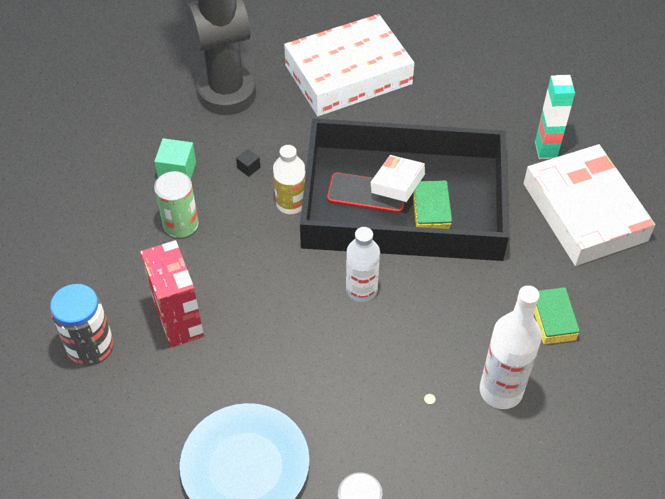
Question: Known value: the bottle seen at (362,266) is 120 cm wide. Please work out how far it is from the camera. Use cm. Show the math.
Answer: 120 cm can't be right, so I'll go by the picture.
True size ≈ 5.5 cm
Opposite edges: (347, 263), (378, 264)
Size in pixels = √((378 - 347)² + (264 - 263)²) = 31 px
Focal length ≈ 1020 px
Distance from the camera = focal length × true size / size in pixels = 1020 × 5.5 / 31 = 181.0 cm
